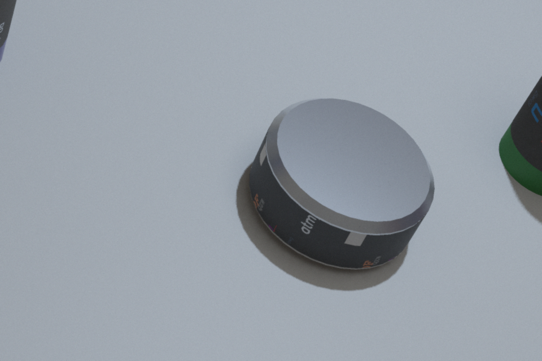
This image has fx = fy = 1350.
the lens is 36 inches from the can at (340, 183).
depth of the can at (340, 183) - 36 inches
